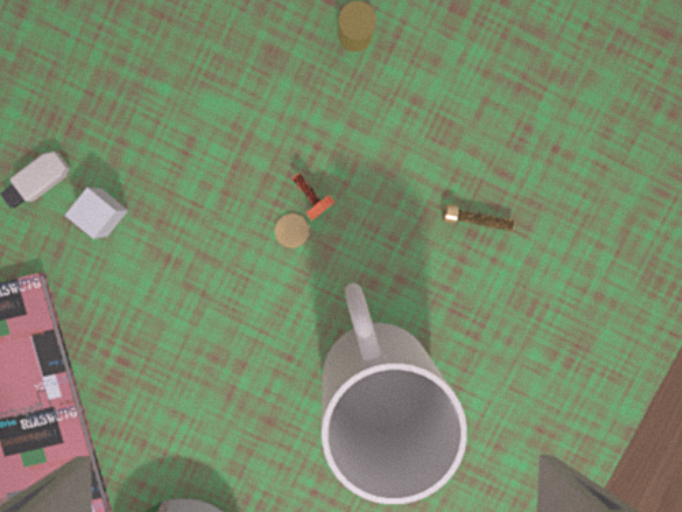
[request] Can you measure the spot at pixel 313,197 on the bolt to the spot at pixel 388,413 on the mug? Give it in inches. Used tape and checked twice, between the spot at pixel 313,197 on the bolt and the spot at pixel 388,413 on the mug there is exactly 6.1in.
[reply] 6.1in.
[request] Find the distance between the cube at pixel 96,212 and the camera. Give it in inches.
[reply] About 13.9in.
